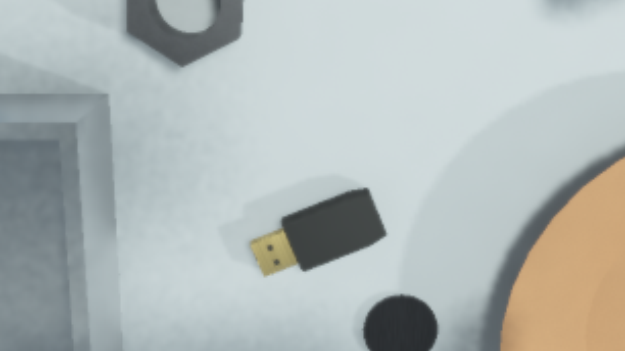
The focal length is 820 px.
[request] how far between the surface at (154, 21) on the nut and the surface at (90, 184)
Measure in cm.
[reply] ~4.9 cm.
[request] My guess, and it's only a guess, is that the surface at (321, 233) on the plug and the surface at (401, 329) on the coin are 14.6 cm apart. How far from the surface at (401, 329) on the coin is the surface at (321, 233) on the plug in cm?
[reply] ~4.5 cm.
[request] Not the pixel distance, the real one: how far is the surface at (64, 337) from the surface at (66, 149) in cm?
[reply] ~8.5 cm.
